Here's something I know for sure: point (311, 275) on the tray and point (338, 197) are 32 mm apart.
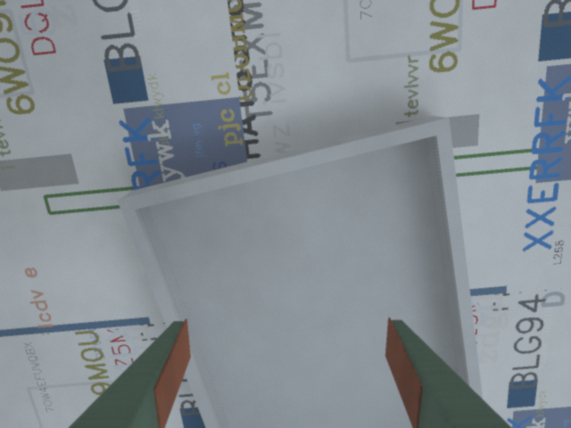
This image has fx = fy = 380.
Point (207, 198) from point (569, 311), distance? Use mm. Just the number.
149
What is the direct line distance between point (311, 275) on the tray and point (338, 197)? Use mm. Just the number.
32
